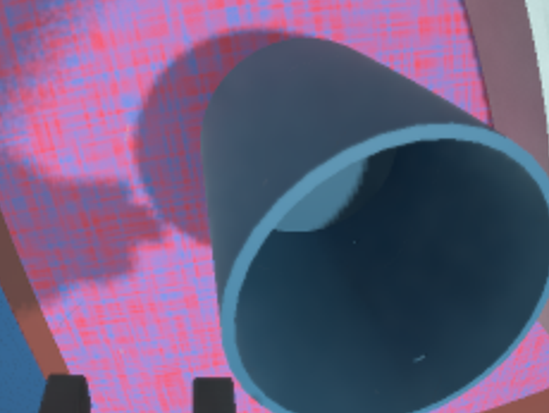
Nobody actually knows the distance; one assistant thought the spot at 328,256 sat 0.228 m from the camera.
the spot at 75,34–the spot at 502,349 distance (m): 0.179
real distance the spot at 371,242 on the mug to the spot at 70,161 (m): 0.128
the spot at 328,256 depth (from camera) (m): 0.203
